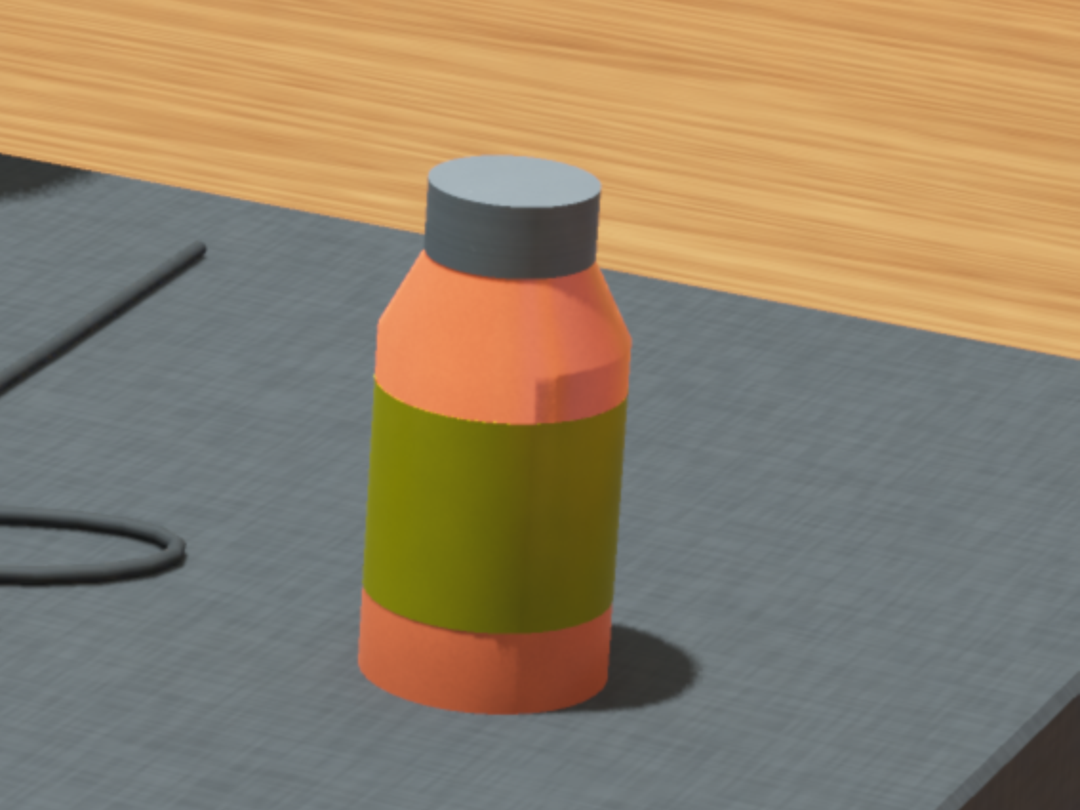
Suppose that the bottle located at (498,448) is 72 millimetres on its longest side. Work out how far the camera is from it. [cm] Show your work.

True size = 7.2 cm (given)
Endpoints: (481, 711), (515, 158)
Apparent size = sqrt((515 - 481)^2 + (711 - 158)^2) = 554 px
Focal length ≈ 6490 px
Depth = focal length * true size / apparent size = 6490 * 7.2 / 554 = 84.3 cm
